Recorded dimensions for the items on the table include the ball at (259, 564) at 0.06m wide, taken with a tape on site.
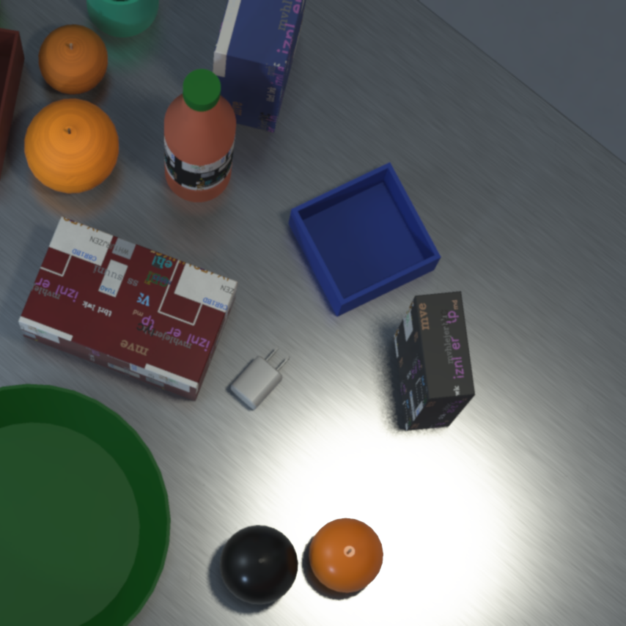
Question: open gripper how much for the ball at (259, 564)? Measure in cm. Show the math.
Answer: Physical size = 6.0 cm (given)
So the width is 6.0 cm.
